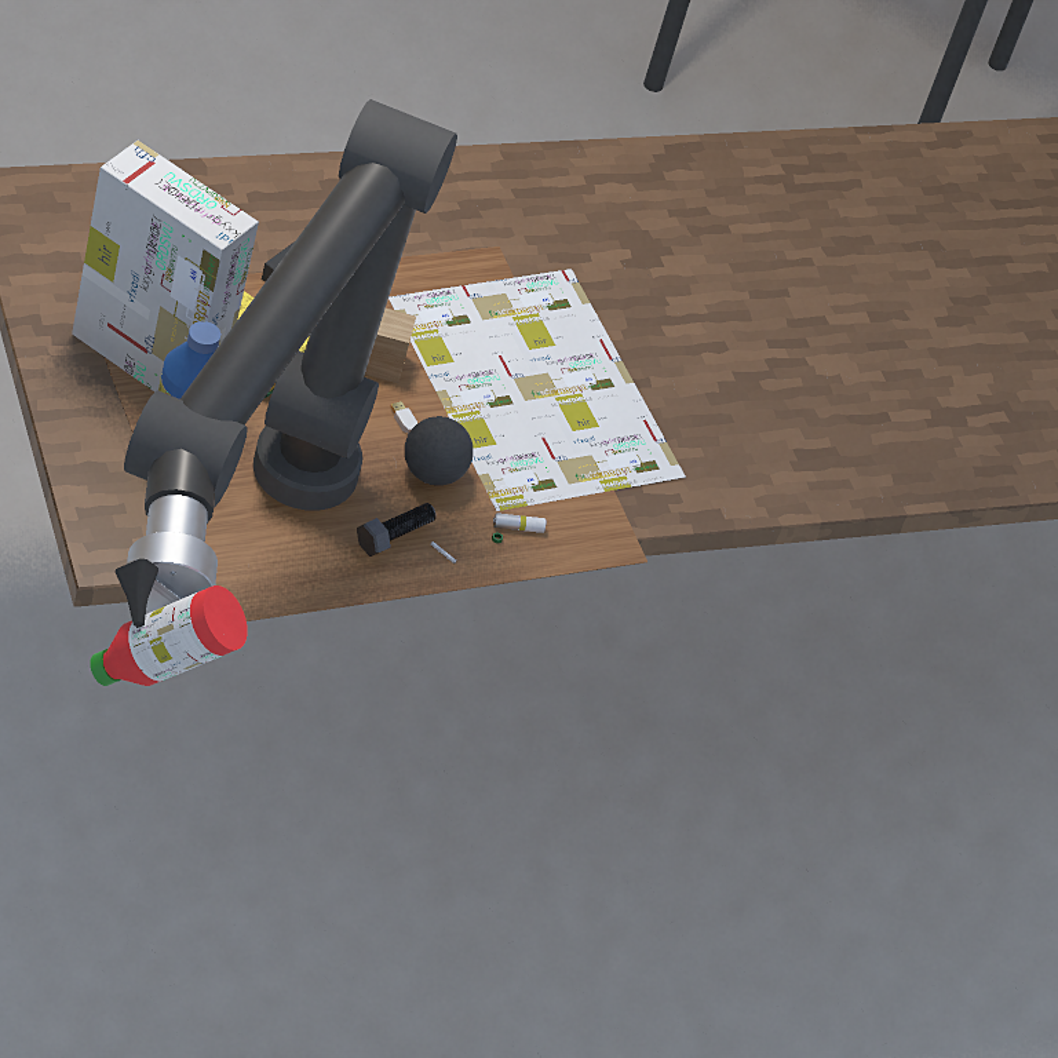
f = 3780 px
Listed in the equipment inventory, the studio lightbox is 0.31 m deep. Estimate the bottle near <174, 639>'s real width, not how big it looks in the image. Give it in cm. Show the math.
Depth ≈ 322.6 cm
Opposite edges: (154, 610), (180, 672)
Size in the image = sqrt((180 - 154)^2 + (672 - 610)^2) = 67 px
Real size = depth * size in the image / focal length = 322.6 * 67 / 3780 = 5.7 cm
